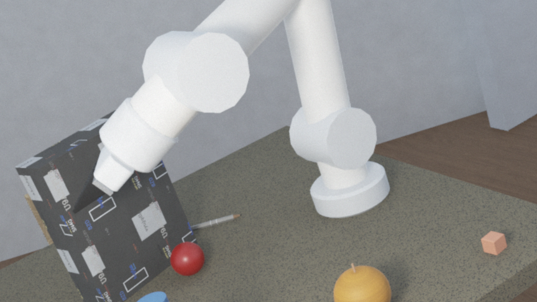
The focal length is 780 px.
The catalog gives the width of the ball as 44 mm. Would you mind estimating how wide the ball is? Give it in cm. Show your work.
Physical span = 4.4 cm (as stated)
Answer: 4.4 cm
